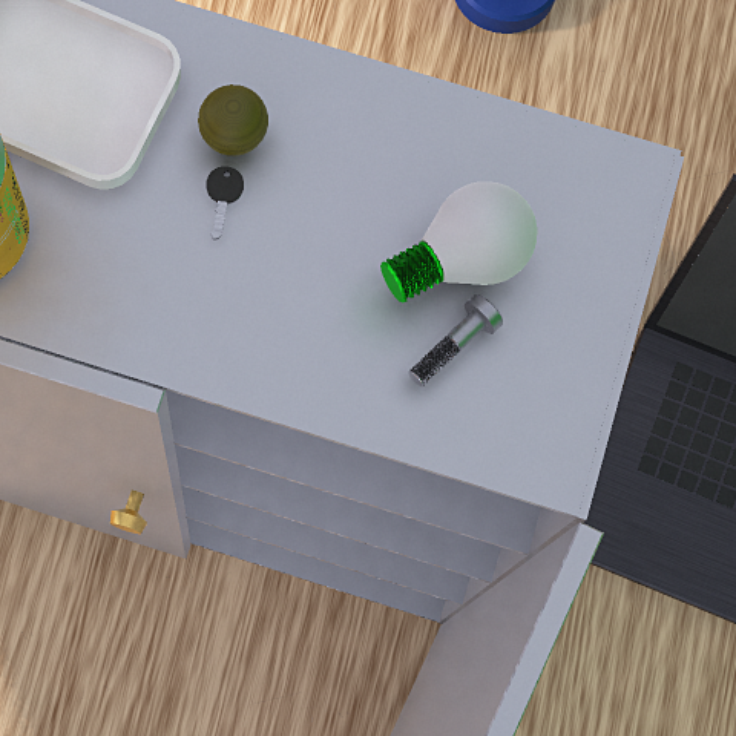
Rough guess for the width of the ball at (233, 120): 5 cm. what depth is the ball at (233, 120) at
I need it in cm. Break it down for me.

True size ≈ 3.8 cm
Edge pixels: (198, 120), (267, 120)
Apparent size = 267 - 198 = 69 px
Focal length ≈ 1660 px
Distance = focal length × true size / apparent size = 1660 × 3.8 / 69 = 91.4 cm
